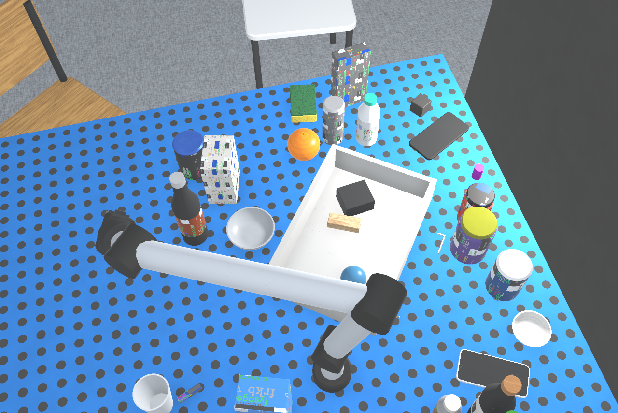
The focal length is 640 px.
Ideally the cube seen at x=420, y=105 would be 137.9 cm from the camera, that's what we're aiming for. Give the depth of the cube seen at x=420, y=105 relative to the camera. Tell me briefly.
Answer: Maybe 163.1 cm.
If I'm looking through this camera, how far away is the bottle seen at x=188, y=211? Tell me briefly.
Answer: Its depth is about 134.4 cm.
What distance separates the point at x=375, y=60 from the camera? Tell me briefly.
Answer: Somewhere near 303 cm.
